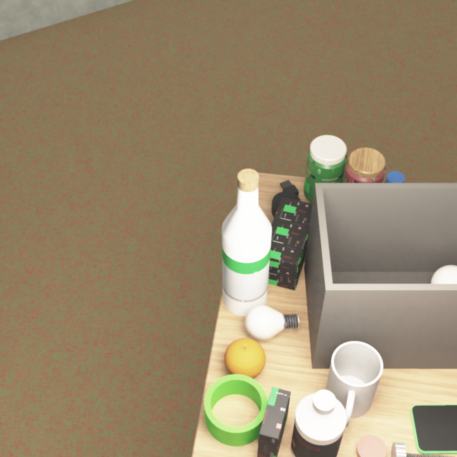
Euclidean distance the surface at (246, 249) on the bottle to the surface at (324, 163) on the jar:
29.2 centimetres.
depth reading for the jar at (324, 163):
132.3 centimetres.
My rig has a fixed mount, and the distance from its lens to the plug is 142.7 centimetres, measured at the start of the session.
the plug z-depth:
142.7 centimetres.
